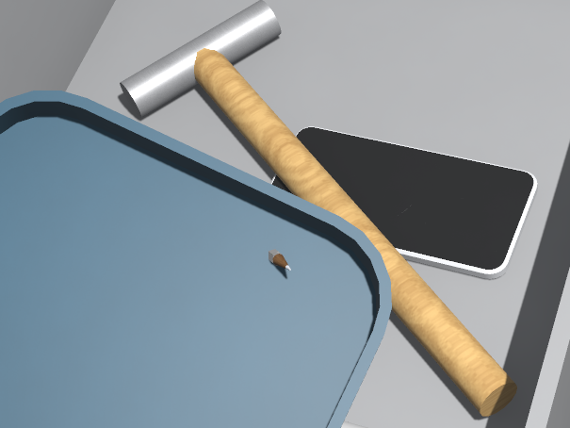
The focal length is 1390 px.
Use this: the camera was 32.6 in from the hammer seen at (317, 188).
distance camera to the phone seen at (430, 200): 32.6 in
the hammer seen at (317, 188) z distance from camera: 32.6 in
